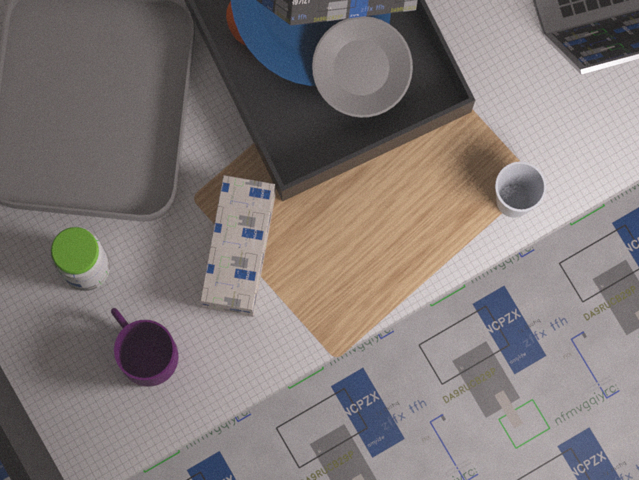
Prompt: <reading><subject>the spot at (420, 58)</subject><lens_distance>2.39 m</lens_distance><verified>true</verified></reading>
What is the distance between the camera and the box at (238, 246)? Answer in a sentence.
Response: It's 2.3 m away.

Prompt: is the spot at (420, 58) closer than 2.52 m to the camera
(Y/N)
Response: Y

